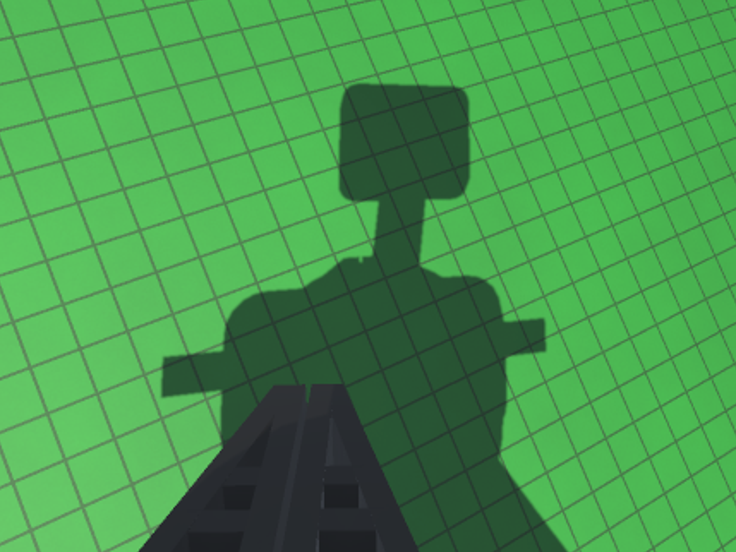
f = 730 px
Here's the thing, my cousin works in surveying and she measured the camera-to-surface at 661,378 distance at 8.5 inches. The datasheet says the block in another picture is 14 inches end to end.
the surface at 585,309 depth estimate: 8.3 inches
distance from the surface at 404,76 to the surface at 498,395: 3.6 inches
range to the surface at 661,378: 8.5 inches
